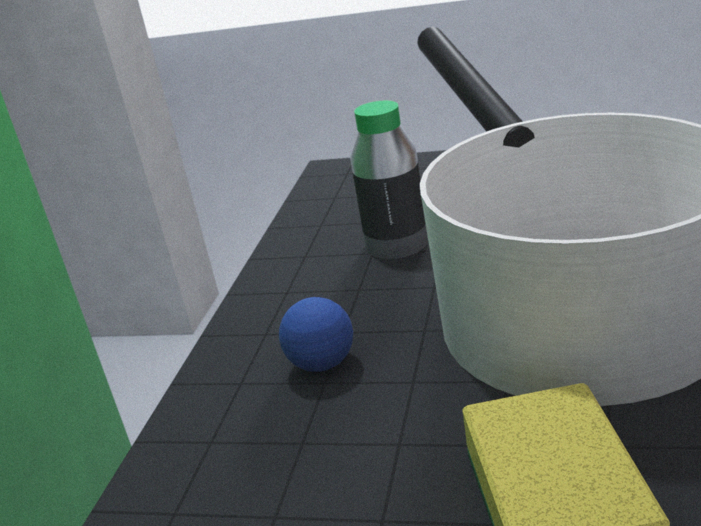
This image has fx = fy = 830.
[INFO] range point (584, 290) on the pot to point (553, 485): 9.6 centimetres
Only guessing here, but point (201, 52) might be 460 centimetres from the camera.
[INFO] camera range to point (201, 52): 481.2 centimetres
